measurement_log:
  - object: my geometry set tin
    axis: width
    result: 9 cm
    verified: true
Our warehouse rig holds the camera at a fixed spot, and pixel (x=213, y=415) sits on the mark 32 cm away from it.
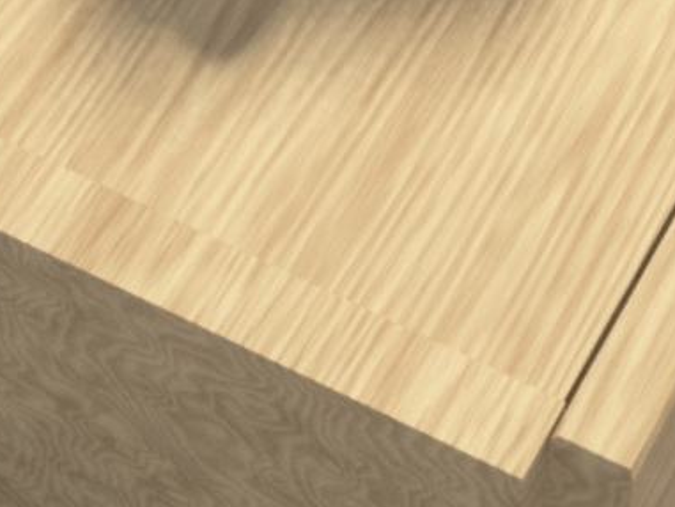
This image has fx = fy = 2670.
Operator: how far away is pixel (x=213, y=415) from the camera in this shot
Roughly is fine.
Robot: That's 32 cm.
